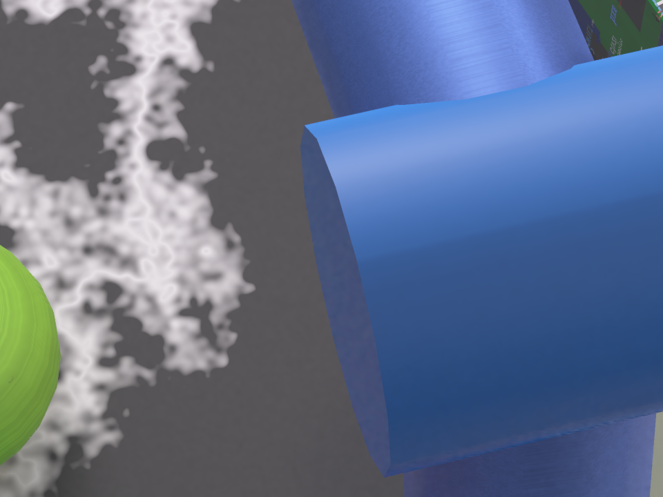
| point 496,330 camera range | 479 millimeters |
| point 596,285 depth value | 480 millimeters |
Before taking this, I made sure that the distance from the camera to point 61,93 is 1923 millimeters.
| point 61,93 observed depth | 1923 millimeters |
